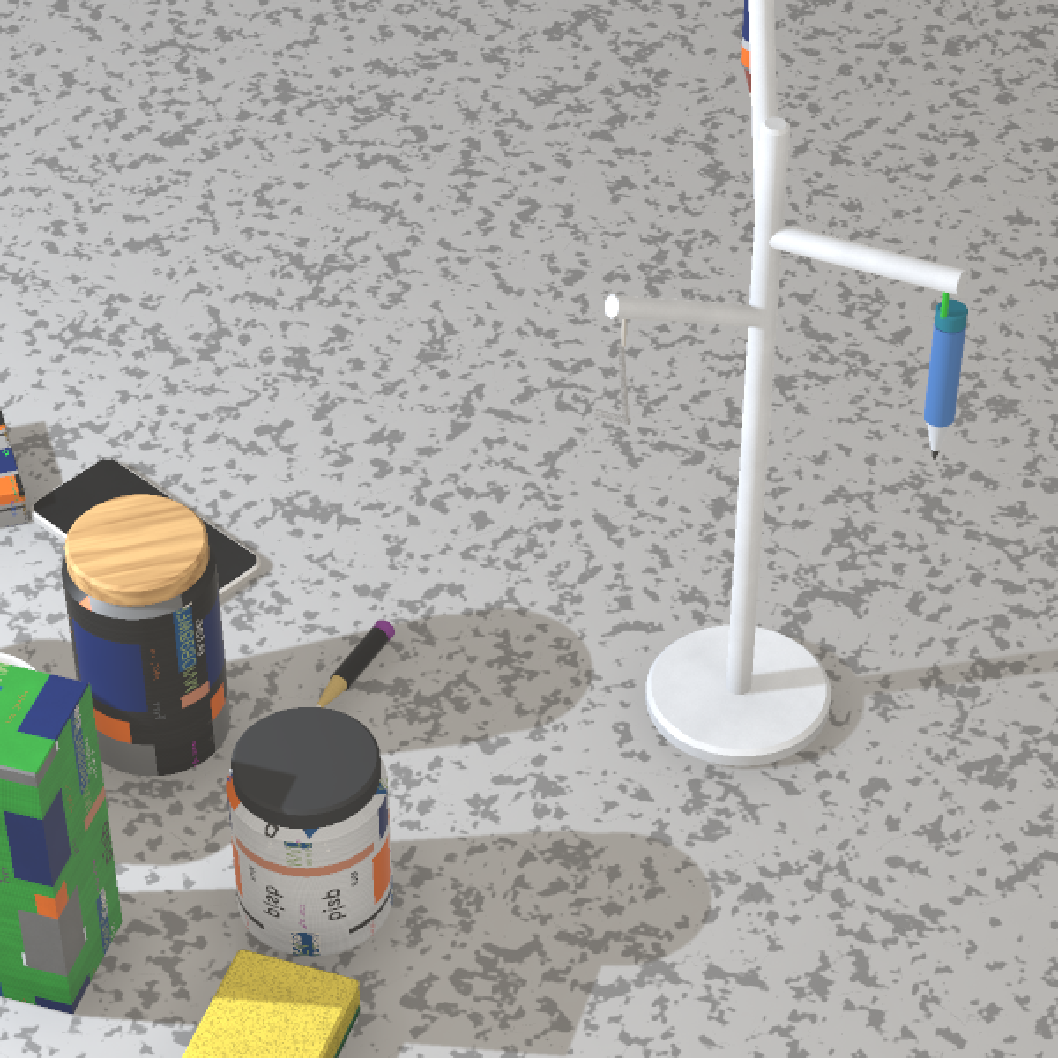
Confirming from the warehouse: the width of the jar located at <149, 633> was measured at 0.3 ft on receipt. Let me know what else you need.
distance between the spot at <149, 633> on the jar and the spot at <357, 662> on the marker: 0.6 ft.
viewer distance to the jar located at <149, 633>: 6.6 ft.
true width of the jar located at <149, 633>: 0.3 ft.
